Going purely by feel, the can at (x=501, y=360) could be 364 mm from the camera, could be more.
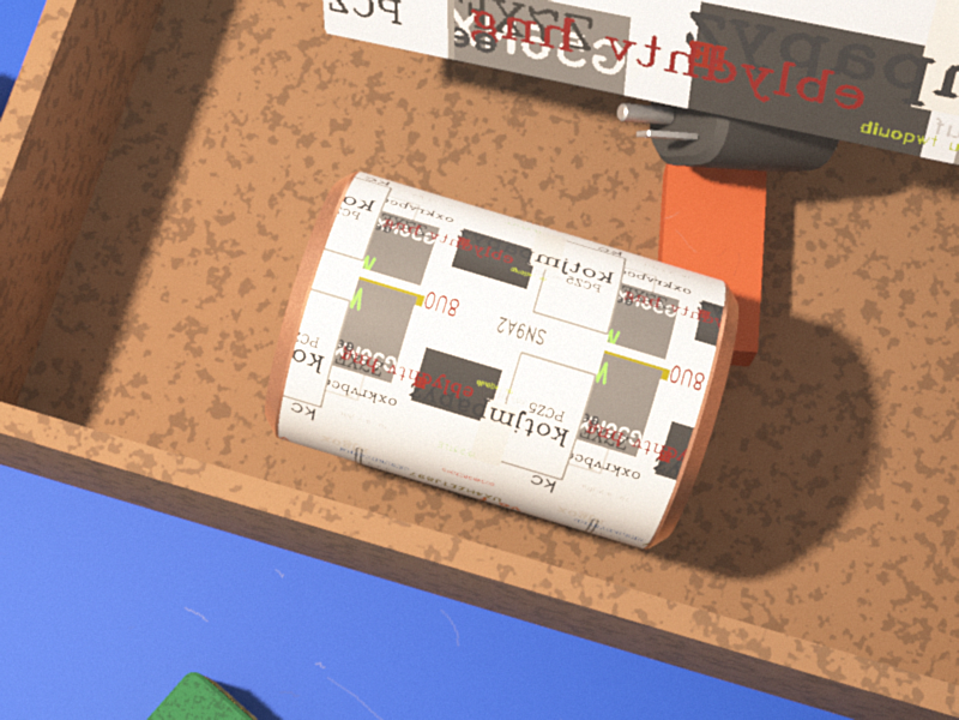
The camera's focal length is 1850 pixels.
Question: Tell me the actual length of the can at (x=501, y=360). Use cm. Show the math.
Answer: Distance: about 45.9 cm
Opposite edges: (290, 296), (713, 424)
Apparent size = sqrt((713 - 290)^2 + (424 - 296)^2) = 442 px
Real size = distance * apparent size / focal length = 45.9 * 442 / 1850 = 11.0 cm
